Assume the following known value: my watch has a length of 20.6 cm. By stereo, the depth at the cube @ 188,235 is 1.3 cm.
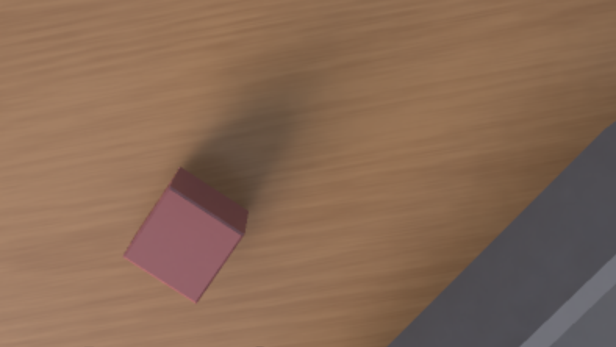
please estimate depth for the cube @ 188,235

That 1.3 cm doesn't fit this picture. I'd estimate 20.2 cm.

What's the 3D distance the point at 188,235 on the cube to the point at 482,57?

They're about 8.3 cm apart.

